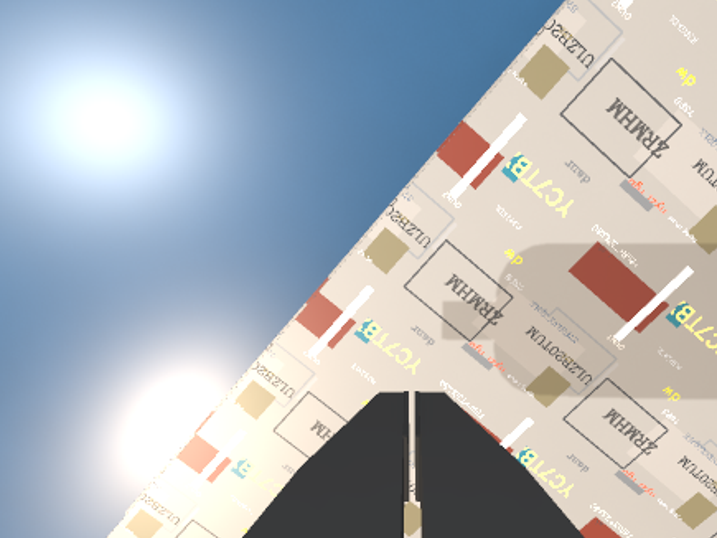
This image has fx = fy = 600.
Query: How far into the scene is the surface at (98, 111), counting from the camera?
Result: About 7.3in.
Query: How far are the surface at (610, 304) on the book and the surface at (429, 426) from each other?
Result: Straight line: 3.5in.
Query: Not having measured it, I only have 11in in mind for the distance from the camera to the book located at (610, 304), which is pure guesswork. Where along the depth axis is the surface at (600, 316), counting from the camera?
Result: The surface at (600, 316) sits about 6.6in away.
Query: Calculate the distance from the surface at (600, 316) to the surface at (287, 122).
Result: ~4.3in
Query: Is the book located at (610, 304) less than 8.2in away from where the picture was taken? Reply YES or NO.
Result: YES
